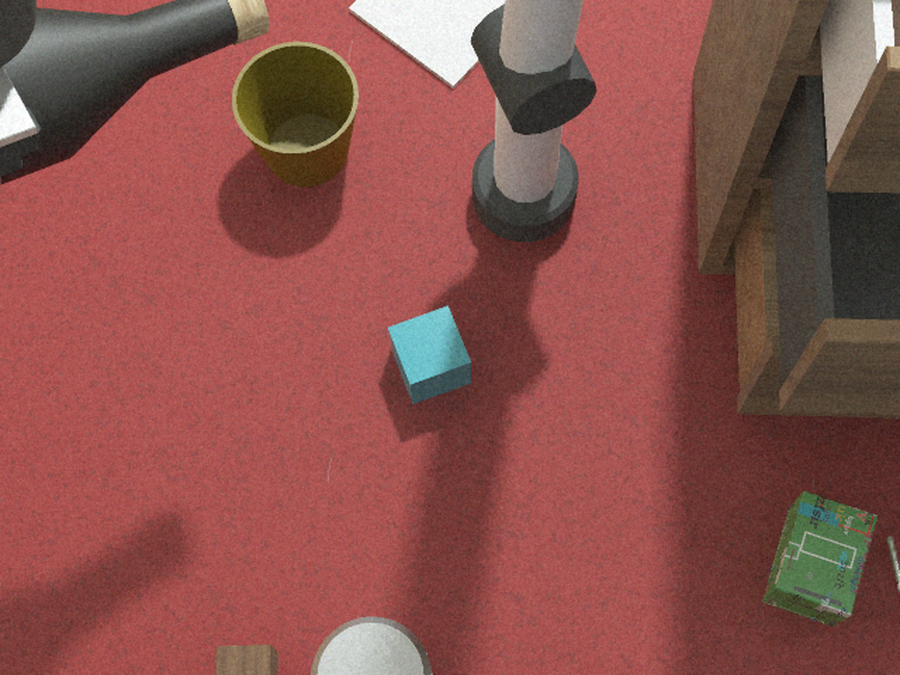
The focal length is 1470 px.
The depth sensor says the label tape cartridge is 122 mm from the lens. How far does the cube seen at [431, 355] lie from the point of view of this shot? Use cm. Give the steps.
True size ≈ 4.4 cm
Edge pixels: (398, 367), (462, 342)
Apparent size = √((462 - 398)² + (367 - 342)²) = 69 px
Depth = focal length · true size / apparent size = 1470 · 4.4 / 69 = 93.7 cm
